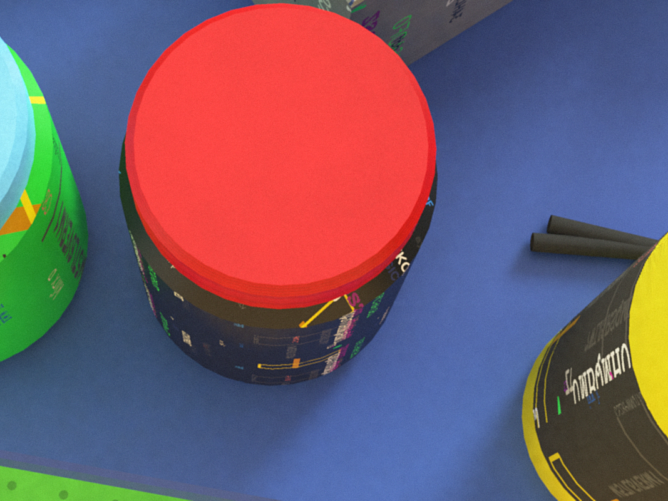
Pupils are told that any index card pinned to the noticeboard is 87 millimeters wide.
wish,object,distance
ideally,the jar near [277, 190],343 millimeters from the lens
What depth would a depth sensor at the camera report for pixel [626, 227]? 388 millimeters
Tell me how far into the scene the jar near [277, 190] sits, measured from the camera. 281 millimeters
